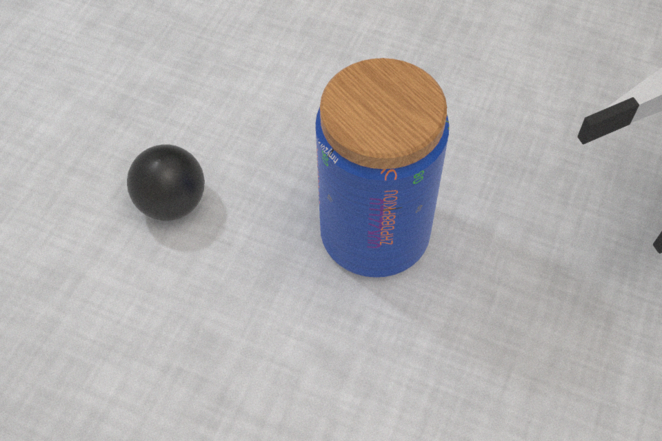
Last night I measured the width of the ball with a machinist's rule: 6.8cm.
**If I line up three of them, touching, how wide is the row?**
20.4cm

